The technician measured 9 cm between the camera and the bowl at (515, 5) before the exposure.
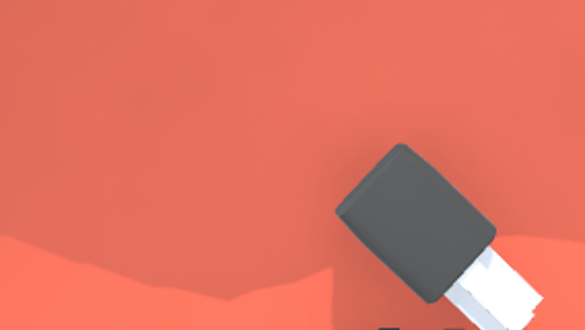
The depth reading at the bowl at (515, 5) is 9 cm.
